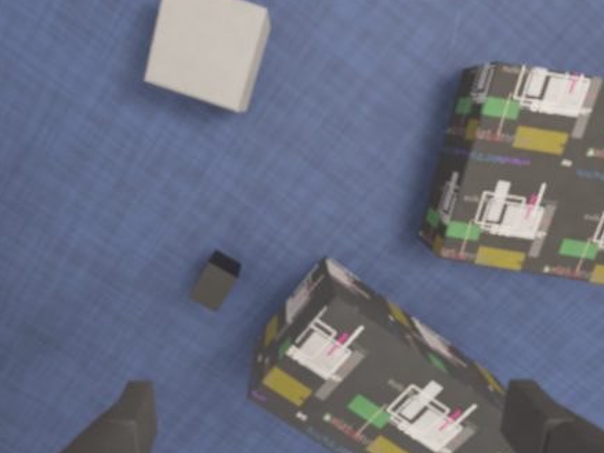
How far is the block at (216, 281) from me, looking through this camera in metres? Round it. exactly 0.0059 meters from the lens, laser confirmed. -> That 0.0059 meters doesn't fit this picture. I'd estimate 0.24 meters.
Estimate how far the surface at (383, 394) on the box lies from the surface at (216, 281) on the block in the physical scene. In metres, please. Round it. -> 0.11 meters
